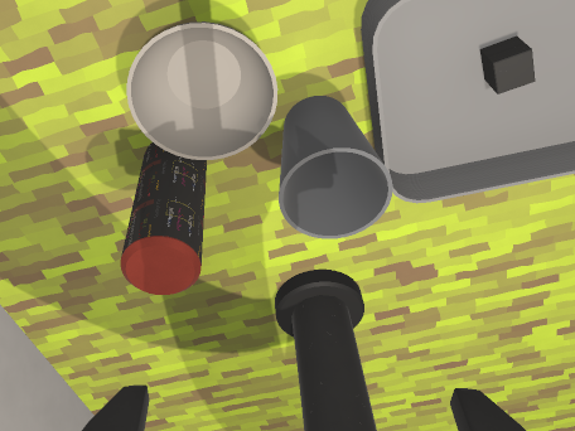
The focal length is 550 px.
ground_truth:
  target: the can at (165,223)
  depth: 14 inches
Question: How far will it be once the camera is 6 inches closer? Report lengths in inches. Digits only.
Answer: 8

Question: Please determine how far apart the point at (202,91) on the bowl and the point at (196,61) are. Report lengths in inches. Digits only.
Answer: 1

